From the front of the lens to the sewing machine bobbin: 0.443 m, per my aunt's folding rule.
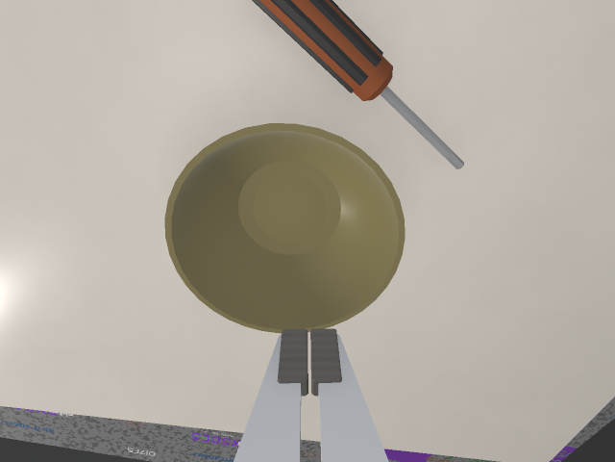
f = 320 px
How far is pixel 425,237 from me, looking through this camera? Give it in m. 0.208
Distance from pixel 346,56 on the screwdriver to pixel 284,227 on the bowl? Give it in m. 0.1
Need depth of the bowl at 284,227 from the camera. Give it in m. 0.2
